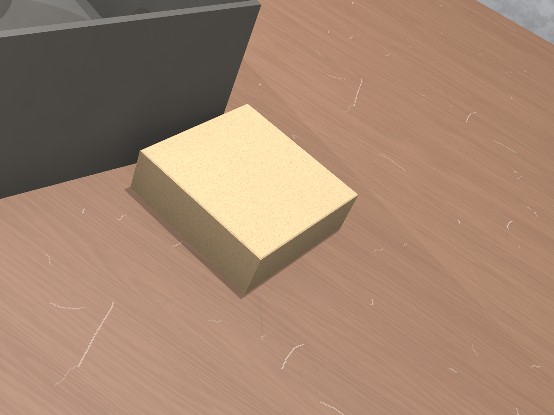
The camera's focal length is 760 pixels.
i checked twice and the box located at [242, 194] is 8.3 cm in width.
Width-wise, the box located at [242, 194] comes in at 8.3 cm.
